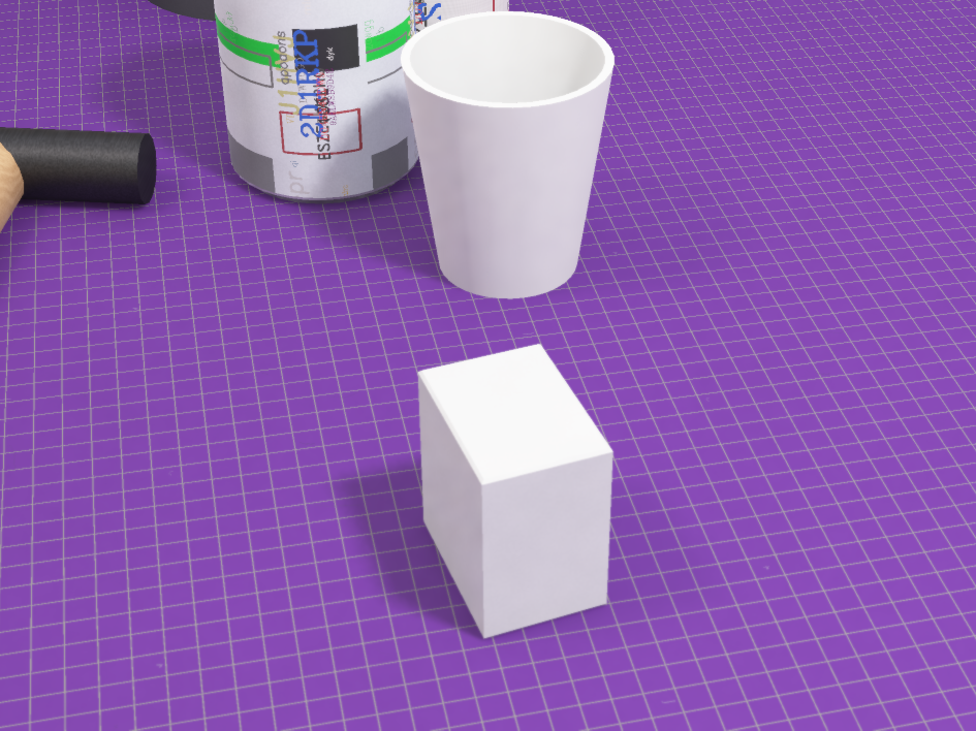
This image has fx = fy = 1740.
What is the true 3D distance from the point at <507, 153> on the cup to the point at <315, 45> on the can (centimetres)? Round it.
10 centimetres
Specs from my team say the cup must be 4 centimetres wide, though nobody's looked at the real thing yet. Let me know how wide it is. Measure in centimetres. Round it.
6 centimetres
